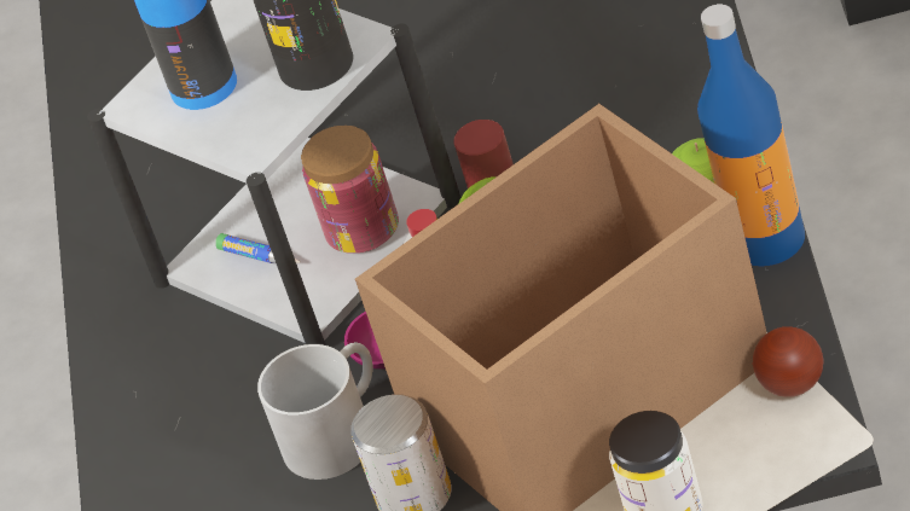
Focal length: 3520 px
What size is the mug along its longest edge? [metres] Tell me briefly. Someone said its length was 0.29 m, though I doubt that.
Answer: My estimate is 0.13 m.
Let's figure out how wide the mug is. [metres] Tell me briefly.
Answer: 0.09 m wide.
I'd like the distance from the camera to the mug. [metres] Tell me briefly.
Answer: Around 3.47 m.
